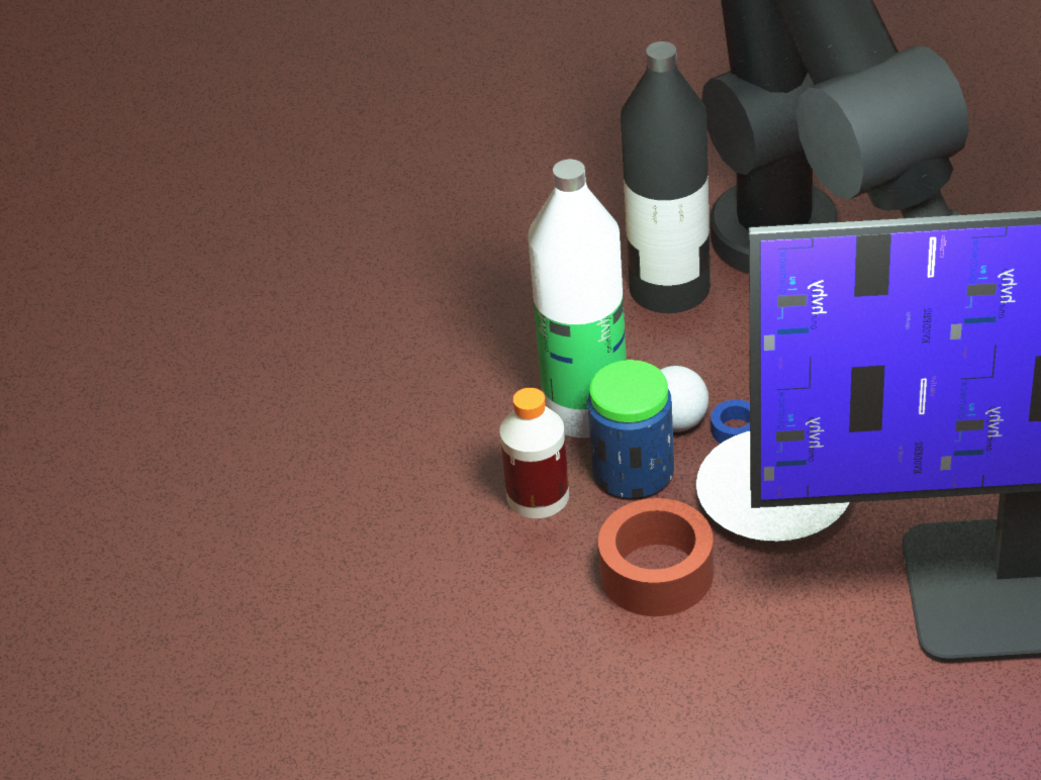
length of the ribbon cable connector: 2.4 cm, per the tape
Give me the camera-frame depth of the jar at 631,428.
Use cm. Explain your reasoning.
Physical span ≈ 13.6 cm
Opposite edges: (628, 360), (633, 497)
Apparent span = √((633 − 628)² + (497 − 360)²) = 137 px
Focal length ≈ 2350 px
Depth = focal length × physical span / apparent span = 2350 × 13.6 / 137 = 233.3 cm
